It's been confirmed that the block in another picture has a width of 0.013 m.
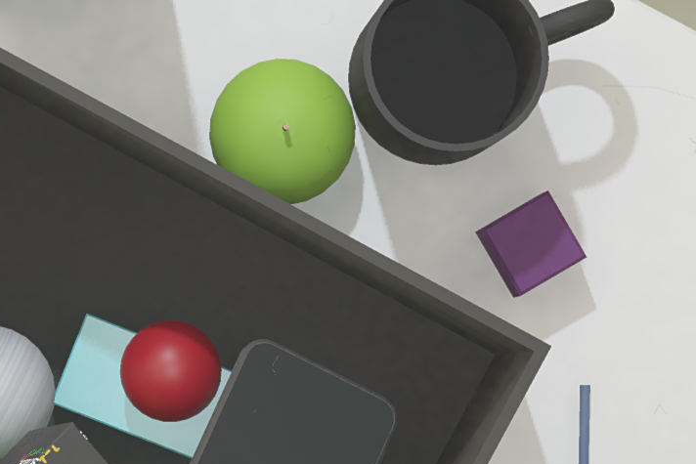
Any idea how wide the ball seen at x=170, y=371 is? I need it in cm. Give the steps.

Depth ≈ 176.6 cm
Edge pixels: (125, 393), (215, 348)
Apparent span = √((215 − 125)² + (393 − 348)²) = 101 px
Focal length ≈ 4220 px
True span = depth × apparent span ÷ focal length = 176.6 × 101 ÷ 4220 = 4.2 cm
